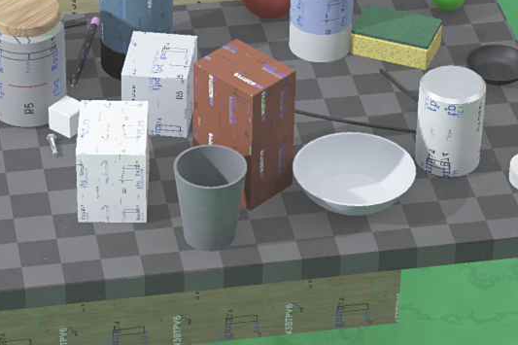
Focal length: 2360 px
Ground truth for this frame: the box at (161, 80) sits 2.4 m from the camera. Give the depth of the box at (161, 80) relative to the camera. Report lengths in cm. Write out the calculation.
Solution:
Depth = 240.0 cm (as stated)
No estimate is needed, so the answer is 240.0 cm.
